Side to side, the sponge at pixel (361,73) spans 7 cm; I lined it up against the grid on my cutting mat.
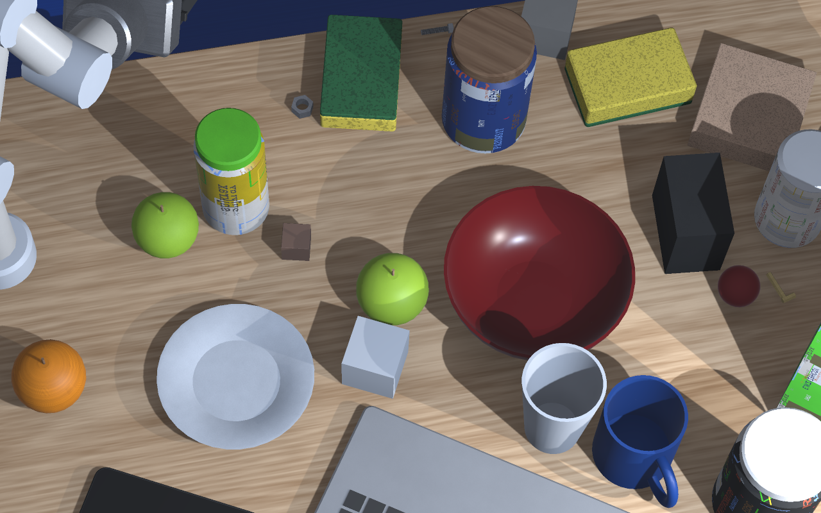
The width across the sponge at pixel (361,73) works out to 7 cm.
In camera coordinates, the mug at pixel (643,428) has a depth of 168 cm.
